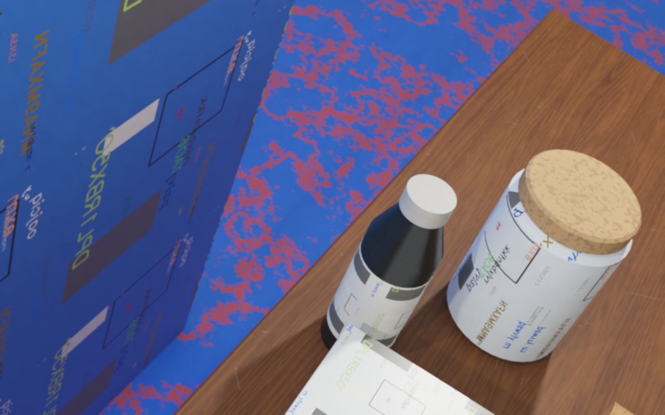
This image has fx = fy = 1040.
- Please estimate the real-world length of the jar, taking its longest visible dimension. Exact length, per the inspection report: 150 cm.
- About 146 millimetres, going by the photo. Is 150 cm a typo?
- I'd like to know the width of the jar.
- 83 millimetres
